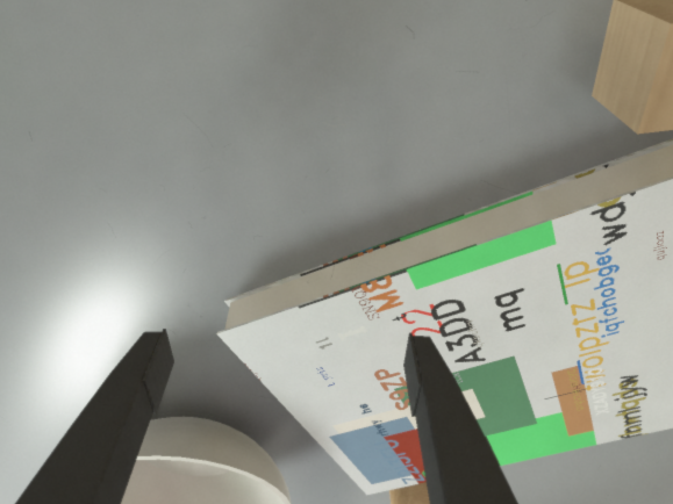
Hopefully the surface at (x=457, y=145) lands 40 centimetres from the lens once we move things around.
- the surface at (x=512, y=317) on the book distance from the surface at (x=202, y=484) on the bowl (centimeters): 21
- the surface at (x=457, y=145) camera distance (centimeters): 15
